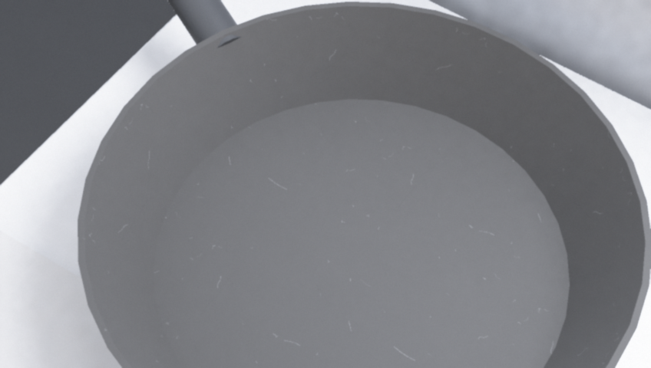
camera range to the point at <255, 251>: 53.4 centimeters
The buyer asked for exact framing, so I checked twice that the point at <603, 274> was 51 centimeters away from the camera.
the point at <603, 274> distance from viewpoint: 51 centimeters
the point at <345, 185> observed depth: 56 centimeters
